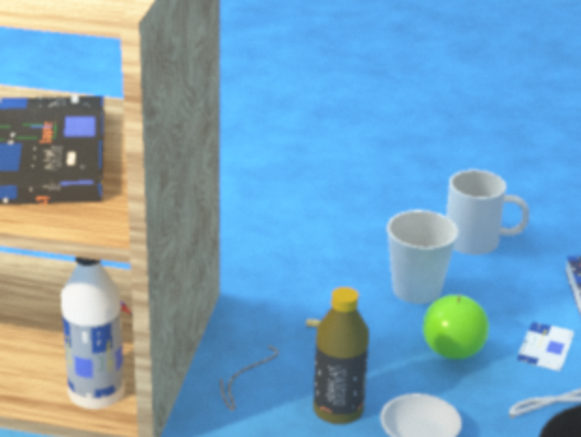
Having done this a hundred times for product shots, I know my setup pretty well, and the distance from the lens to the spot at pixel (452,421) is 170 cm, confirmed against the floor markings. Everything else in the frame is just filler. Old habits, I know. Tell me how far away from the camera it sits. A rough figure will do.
170 cm
